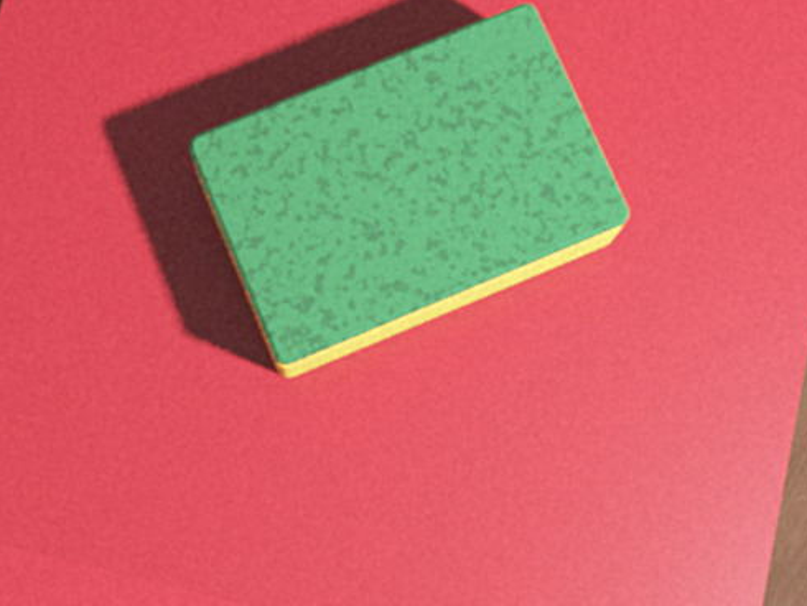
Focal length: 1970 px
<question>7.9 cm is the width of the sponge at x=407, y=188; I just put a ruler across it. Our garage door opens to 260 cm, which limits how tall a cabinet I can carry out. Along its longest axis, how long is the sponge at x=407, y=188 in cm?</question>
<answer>11.8</answer>
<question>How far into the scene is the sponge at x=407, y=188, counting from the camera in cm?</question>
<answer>60.5</answer>
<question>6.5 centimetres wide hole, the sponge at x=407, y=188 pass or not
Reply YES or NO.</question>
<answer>NO</answer>
